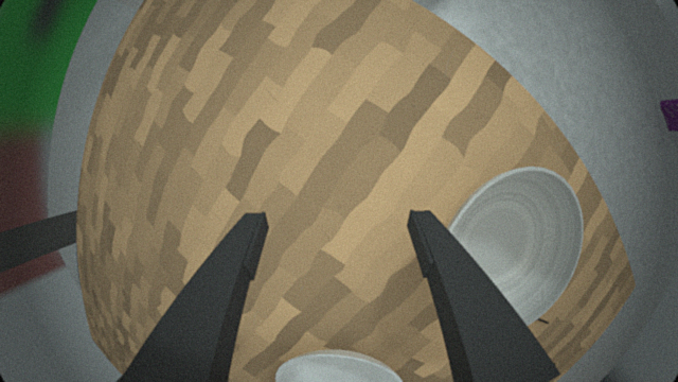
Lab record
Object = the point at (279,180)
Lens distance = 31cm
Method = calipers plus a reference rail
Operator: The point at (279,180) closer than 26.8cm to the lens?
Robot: no
